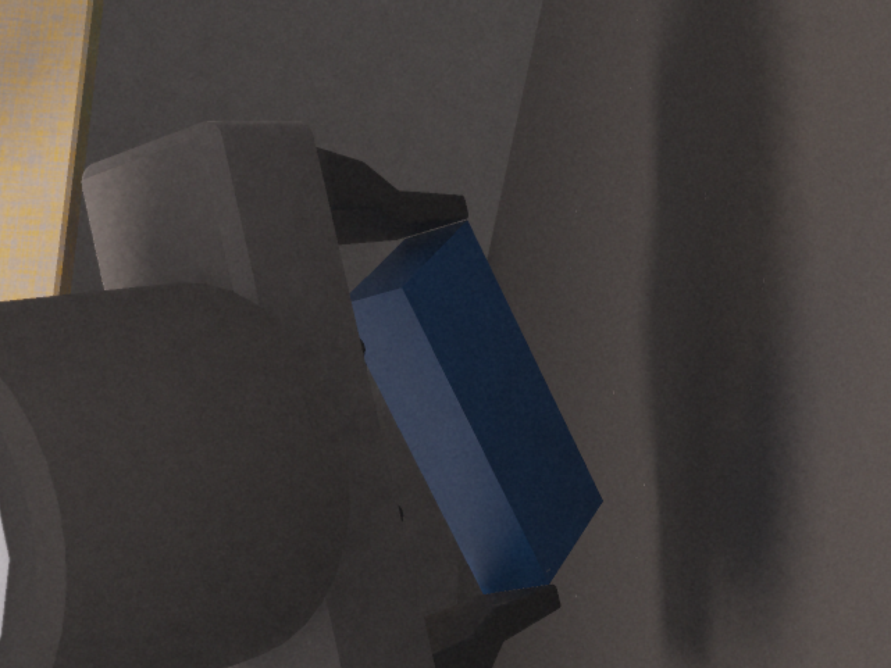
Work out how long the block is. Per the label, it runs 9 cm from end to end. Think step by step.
Real span ≈ 9.0 cm, as given
There's nothing to calculate: the length is 9.0 cm.
